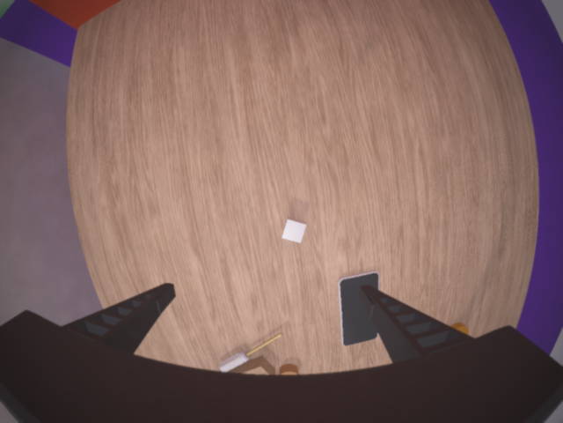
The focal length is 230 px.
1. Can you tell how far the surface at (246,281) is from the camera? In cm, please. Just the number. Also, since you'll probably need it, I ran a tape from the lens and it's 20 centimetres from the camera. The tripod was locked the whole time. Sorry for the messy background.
20
